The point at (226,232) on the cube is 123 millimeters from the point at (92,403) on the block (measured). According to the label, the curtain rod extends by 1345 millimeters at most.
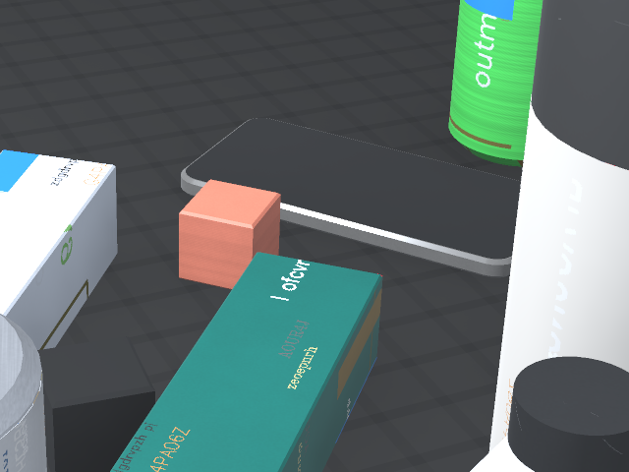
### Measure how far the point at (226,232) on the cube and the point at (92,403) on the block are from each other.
You said it's 123 millimeters.

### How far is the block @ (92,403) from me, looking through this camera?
Depth: 486 millimeters.

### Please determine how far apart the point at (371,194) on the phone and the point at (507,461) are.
I get 310 millimeters.

